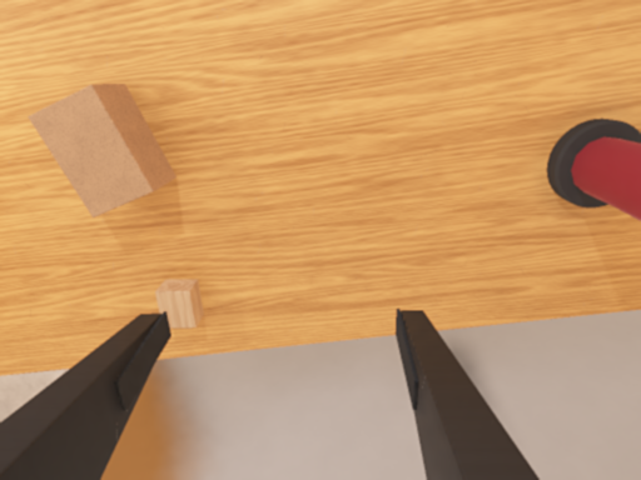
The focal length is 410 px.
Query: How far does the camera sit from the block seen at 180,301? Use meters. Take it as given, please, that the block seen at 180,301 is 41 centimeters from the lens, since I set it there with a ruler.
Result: 0.41 m
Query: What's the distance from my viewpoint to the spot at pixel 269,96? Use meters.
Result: 0.362 m
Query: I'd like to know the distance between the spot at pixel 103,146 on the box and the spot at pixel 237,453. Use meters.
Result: 0.452 m
